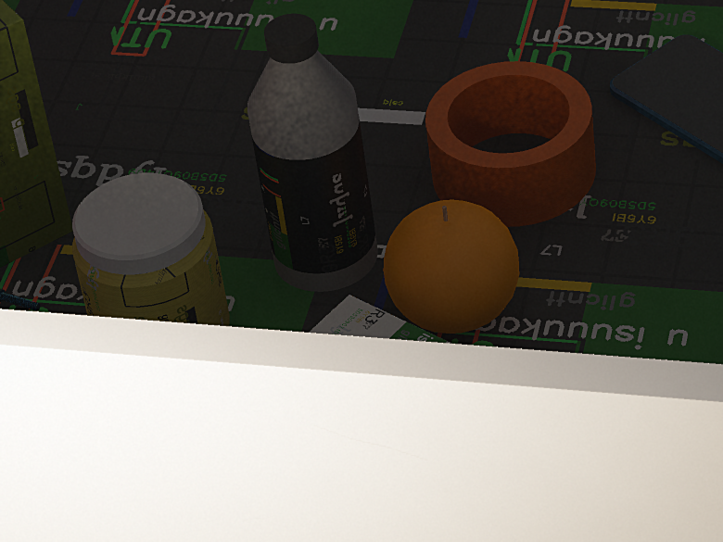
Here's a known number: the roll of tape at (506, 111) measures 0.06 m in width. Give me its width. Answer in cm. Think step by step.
True size = 6.0 cm (from the question)
No estimate is needed, so the answer is 6.0 cm.
